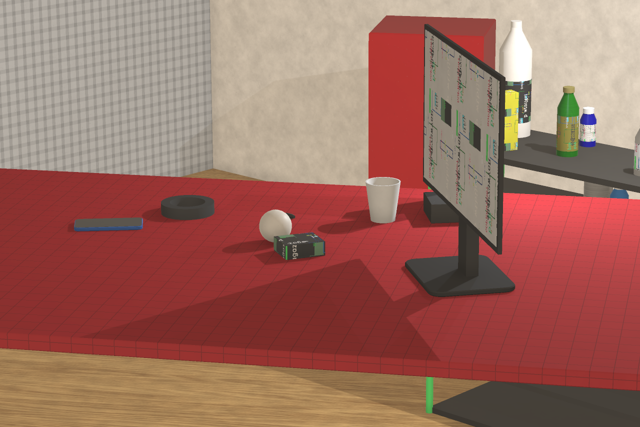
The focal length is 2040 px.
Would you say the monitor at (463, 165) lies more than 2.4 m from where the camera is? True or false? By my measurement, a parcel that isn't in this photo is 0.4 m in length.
true
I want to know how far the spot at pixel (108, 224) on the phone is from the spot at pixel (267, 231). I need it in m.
0.4 m
